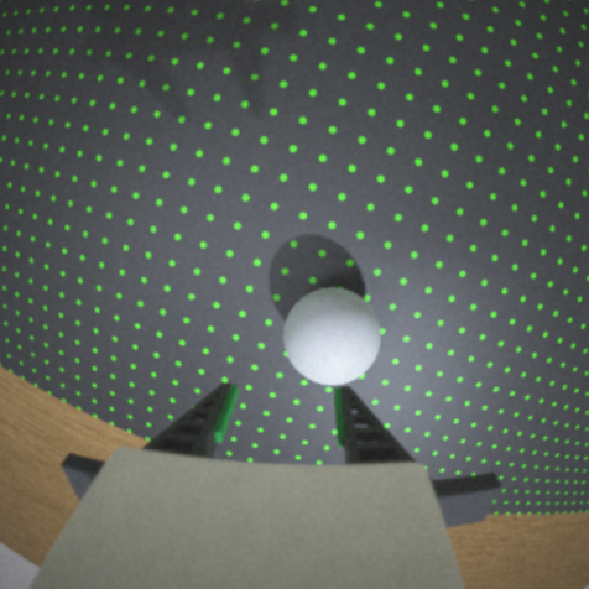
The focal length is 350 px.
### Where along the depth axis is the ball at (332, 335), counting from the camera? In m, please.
0.208

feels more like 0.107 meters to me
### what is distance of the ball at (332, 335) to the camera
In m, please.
0.208

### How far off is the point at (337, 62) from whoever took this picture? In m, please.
0.212

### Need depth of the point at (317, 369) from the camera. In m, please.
0.215

